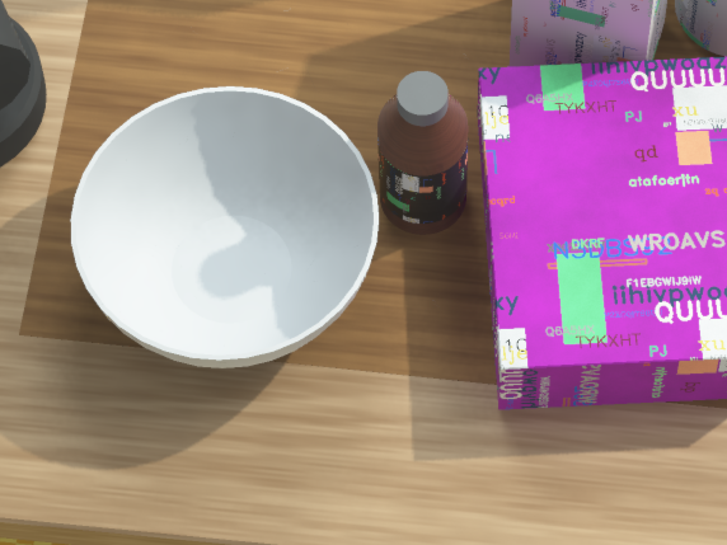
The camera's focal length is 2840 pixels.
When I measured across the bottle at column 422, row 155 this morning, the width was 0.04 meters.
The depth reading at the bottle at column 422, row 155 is 1.29 meters.
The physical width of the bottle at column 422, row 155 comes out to 0.04 meters.
